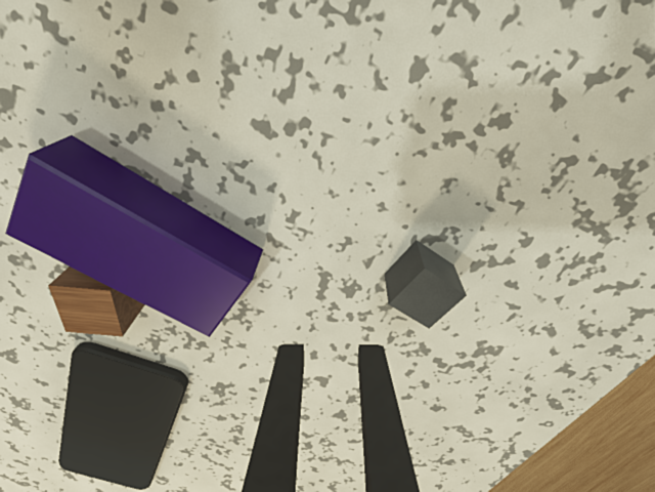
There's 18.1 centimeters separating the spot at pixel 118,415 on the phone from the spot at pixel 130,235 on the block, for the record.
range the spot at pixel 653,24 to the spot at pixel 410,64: 9.4 centimeters.
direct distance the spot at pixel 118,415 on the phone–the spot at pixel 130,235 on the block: 18.1 centimeters.
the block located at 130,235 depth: 17.7 centimeters.
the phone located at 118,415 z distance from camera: 28.6 centimeters.
